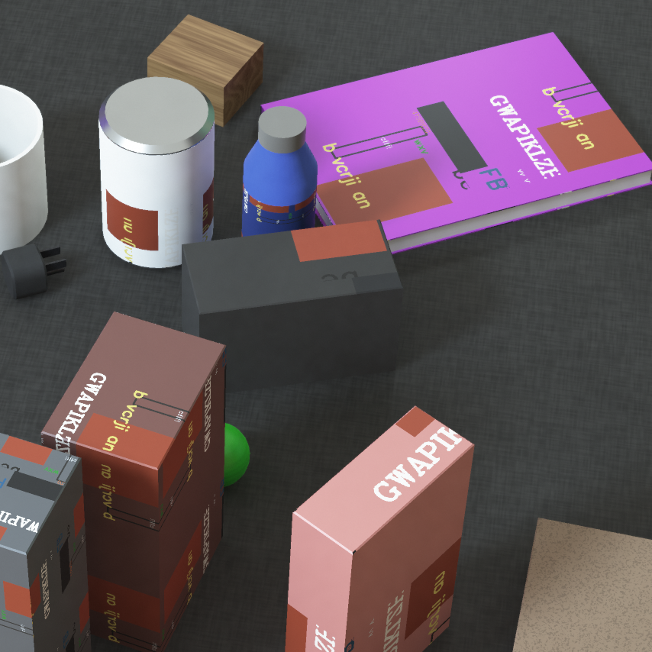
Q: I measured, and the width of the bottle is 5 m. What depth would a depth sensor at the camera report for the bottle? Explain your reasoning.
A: 5 m can't be right, so I'll go by the picture.
True span ≈ 4.6 cm
Endpoints: (244, 170), (317, 172)
Apparent span = √((317 − 244)² + (172 − 170)²) = 73 px
Focal length ≈ 2280 px
Distance = focal length × true span ÷ apparent span = 2280 × 4.6 ÷ 73 = 143.7 cm
